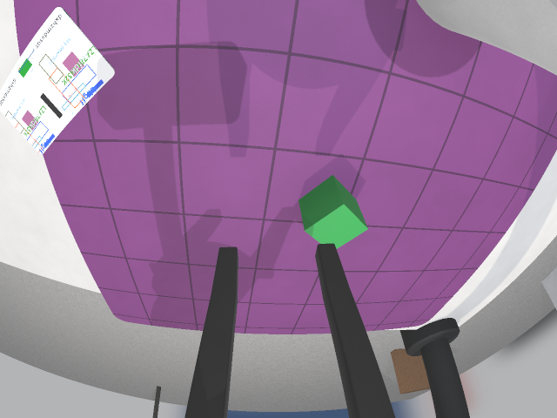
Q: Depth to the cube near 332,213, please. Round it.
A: 16 cm from the camera.
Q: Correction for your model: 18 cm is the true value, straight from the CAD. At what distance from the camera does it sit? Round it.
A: Depth: 18 cm.
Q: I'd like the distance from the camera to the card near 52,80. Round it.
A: The camera is 13 cm from the card near 52,80.
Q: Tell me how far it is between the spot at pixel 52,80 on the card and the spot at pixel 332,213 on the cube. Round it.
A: 20 cm
